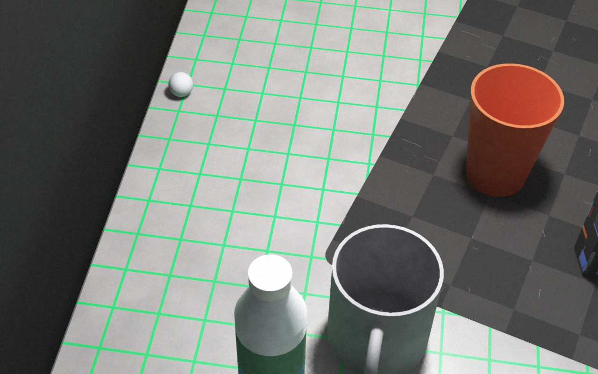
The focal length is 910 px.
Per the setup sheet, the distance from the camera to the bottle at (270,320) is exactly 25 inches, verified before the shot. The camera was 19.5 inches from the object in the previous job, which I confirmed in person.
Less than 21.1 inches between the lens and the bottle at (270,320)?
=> No.
